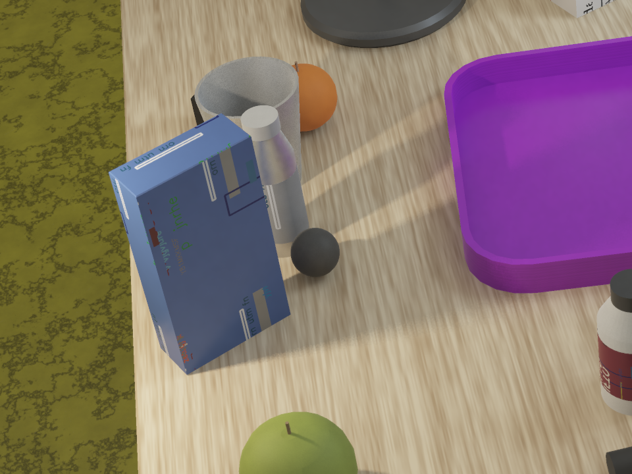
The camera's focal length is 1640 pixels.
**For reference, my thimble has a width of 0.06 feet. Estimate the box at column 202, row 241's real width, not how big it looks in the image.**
0.3 feet

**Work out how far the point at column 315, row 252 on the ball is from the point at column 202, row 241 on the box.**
0.4 feet

